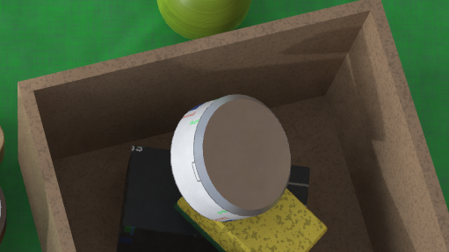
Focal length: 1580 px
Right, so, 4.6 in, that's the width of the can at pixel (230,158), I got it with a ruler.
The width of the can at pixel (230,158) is 4.6 in.
